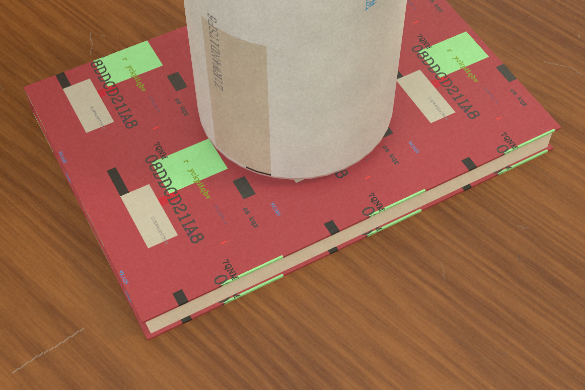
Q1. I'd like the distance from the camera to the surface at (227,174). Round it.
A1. around 0.35m

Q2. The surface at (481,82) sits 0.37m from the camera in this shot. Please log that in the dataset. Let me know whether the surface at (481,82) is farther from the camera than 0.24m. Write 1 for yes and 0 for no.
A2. 1

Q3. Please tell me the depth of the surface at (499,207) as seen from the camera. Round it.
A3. around 0.35m

